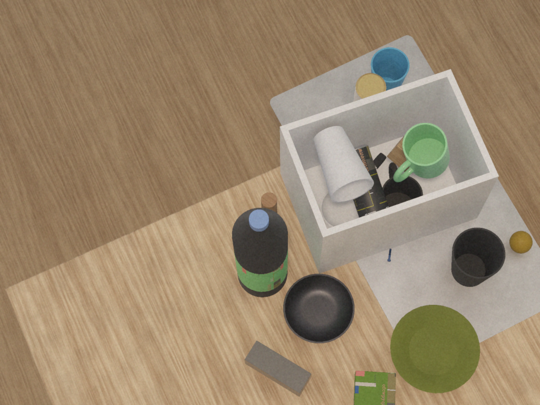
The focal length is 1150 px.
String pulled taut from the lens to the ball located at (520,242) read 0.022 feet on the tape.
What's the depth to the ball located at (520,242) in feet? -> That 0.022 feet doesn't fit this picture. I'd estimate 6.6 feet.
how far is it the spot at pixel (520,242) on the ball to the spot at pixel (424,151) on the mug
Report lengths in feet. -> 0.8 feet
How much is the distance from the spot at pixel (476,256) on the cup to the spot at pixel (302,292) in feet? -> It comes to 1 foot.
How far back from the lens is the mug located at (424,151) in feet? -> Estimated at 6.4 feet.
